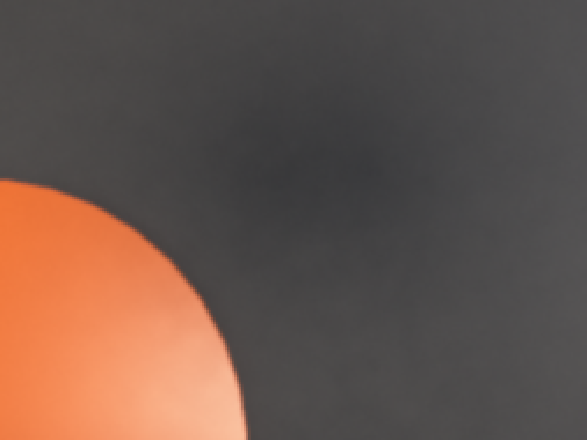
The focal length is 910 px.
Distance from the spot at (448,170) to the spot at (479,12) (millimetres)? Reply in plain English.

About 28 mm, straight-line.

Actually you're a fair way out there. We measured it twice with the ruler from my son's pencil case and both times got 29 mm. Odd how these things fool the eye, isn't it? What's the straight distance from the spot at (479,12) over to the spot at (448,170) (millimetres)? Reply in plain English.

No need to estimate: it's 29 mm.

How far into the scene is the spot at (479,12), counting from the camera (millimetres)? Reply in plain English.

167 mm from the camera.

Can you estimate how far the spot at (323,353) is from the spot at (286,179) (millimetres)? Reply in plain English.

I get 32 mm.

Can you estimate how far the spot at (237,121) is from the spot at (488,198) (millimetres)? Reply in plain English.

It comes to 46 mm.

